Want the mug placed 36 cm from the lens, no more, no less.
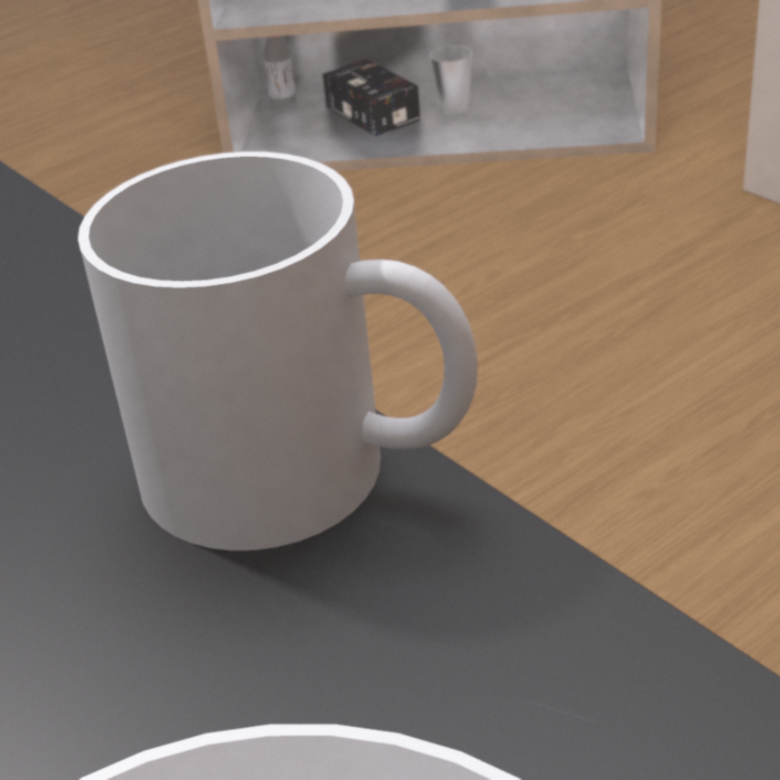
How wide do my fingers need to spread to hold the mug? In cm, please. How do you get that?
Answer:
Distance from the camera ≈ 38.9 cm
Opposite edges: (113, 382), (454, 298)
Apparent size = √((454 - 113)² + (382 - 298)²) = 351 px
Focal length ≈ 1320 px
Actual size = distance from the camera × apparent size / focal length = 38.9 × 351 / 1320 = 10.3 cm
